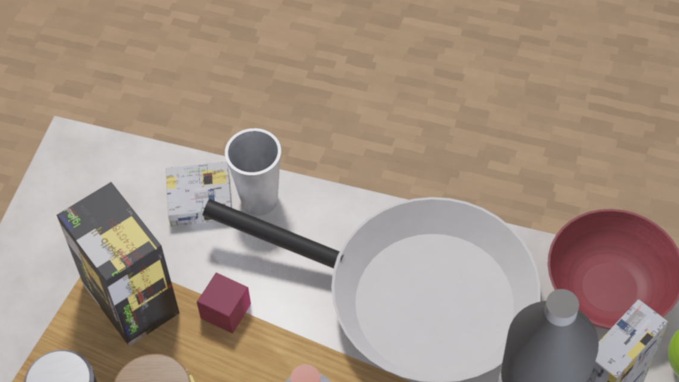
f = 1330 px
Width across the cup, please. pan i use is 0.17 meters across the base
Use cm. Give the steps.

Depth: about 154.9 cm
Edges: (230, 172), (279, 172)
Size in pixels = 279 - 230 = 49 px
Physical size = depth * size in pixels / focal length = 154.9 * 49 / 1330 = 5.7 cm
